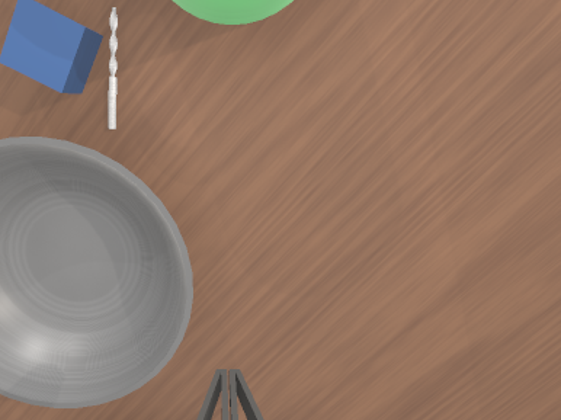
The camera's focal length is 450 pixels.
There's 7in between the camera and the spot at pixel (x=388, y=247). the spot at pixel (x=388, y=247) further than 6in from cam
yes
